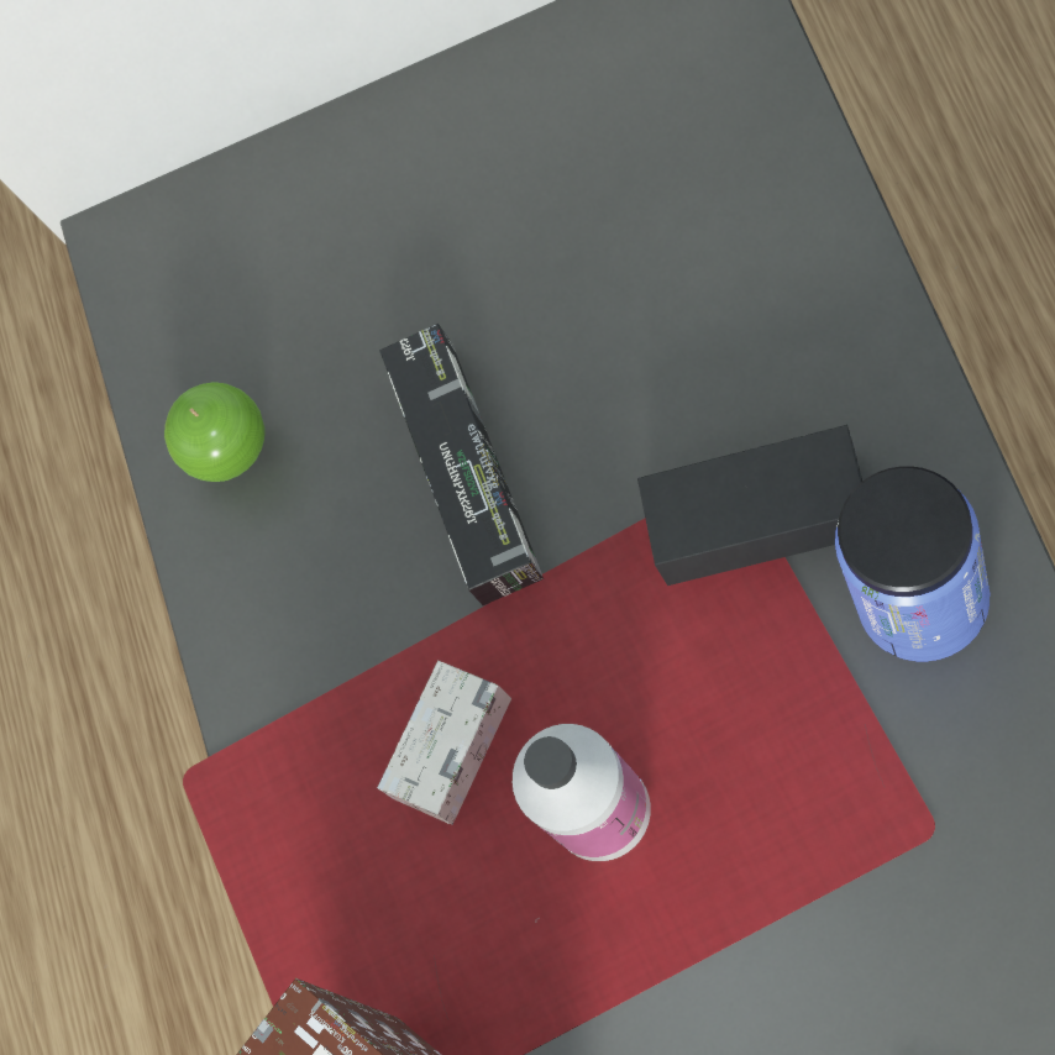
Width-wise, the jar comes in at 0.08 m.
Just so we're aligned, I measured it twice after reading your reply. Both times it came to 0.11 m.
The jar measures 0.11 m across.
